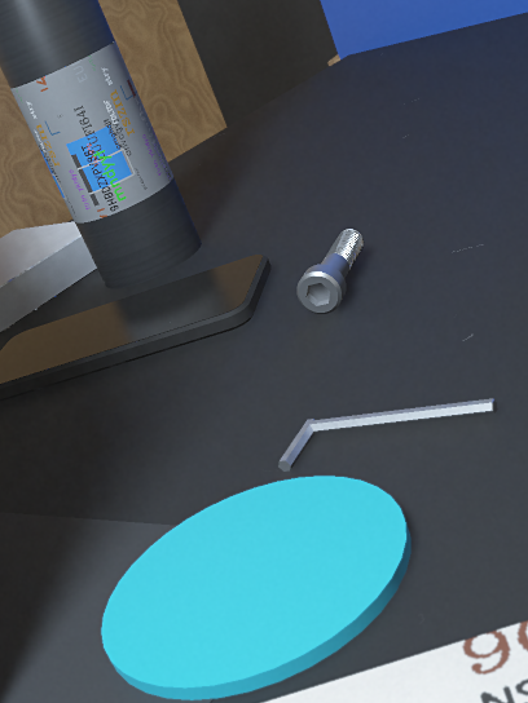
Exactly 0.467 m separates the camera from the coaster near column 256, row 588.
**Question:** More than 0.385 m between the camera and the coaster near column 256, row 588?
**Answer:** Yes.

